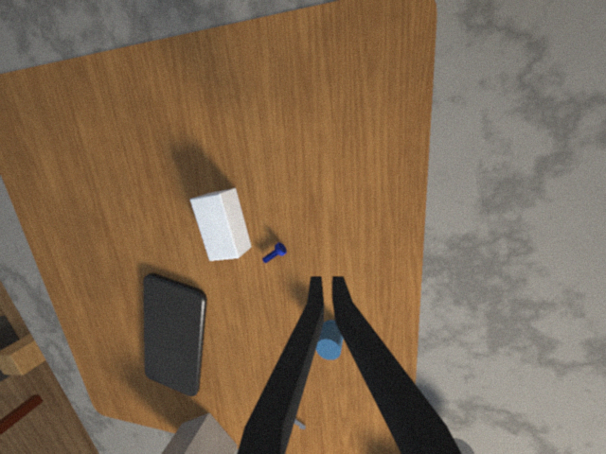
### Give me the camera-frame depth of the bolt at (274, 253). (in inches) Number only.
9.2

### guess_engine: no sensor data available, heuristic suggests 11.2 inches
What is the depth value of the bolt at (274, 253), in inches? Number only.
9.2

